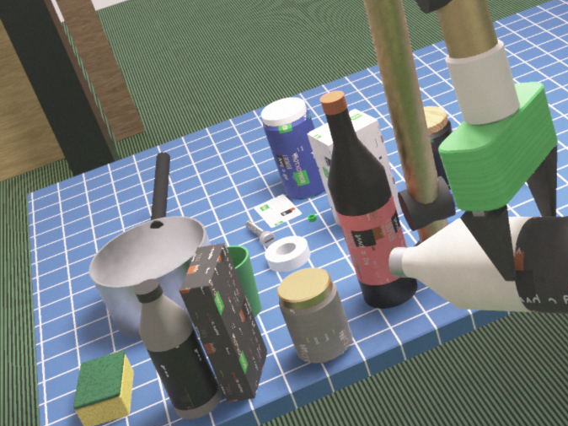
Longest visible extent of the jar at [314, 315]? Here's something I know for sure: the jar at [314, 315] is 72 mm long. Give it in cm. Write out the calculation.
Actual span ≈ 7.2 cm (as stated)
There's nothing to calculate: the length is 7.2 cm.
